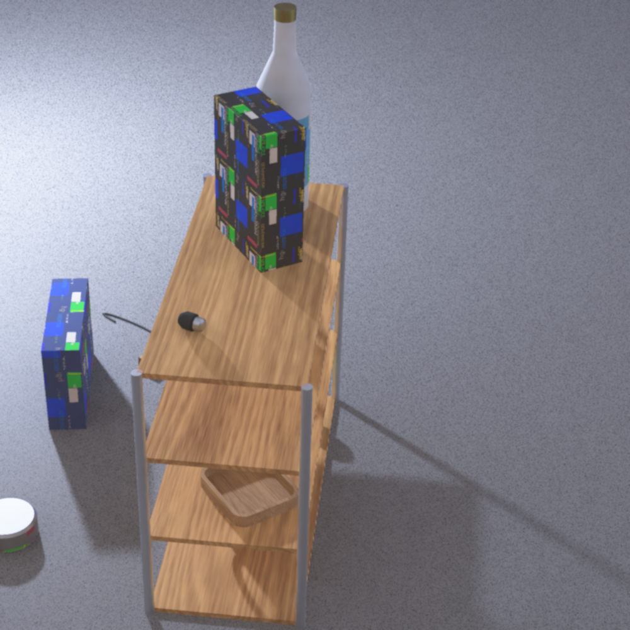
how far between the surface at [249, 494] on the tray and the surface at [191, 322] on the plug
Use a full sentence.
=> Between the surface at [249, 494] on the tray and the surface at [191, 322] on the plug, the distance is 0.9 ft.
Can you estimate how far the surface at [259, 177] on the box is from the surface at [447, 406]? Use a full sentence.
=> Measured in 3D, the distance from the surface at [259, 177] on the box to the surface at [447, 406] is 2.2 ft.
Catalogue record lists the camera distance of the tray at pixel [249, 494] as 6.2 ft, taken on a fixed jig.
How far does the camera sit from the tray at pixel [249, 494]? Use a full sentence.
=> Seen from the camera, the tray at pixel [249, 494] lies at a depth of 6.2 ft.
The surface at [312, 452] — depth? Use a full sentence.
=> The surface at [312, 452] has a depth from the camera of 6.5 ft.
